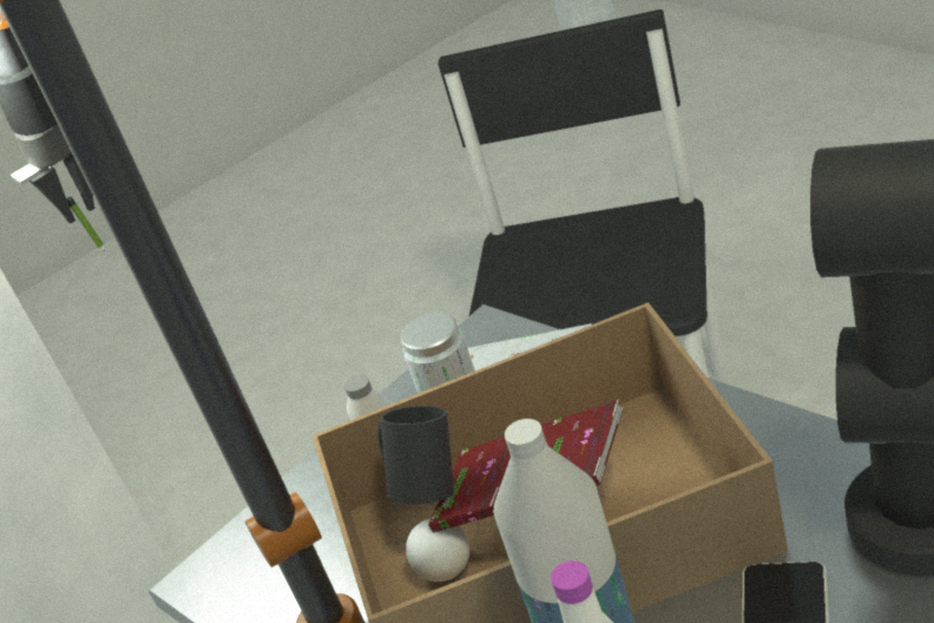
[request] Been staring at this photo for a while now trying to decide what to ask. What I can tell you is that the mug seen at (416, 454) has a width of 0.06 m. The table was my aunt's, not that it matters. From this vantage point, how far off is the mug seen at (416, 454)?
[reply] The camera is 1.18 m from the mug seen at (416, 454).
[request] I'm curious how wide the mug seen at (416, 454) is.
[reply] It's 0.06 m.
